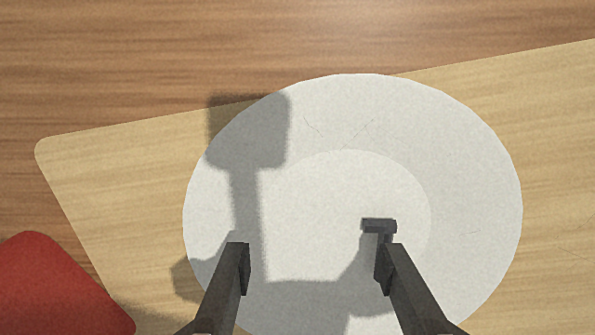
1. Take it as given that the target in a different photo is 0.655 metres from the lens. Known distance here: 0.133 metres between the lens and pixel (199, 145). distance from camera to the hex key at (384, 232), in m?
0.135 metres.
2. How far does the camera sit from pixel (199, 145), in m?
0.133 metres.
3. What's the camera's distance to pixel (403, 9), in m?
0.109 metres.
